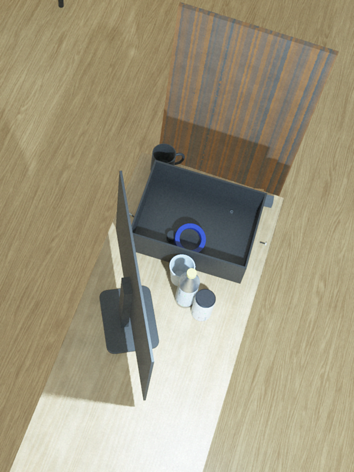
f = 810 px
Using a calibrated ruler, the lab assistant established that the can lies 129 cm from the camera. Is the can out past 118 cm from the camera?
Yes
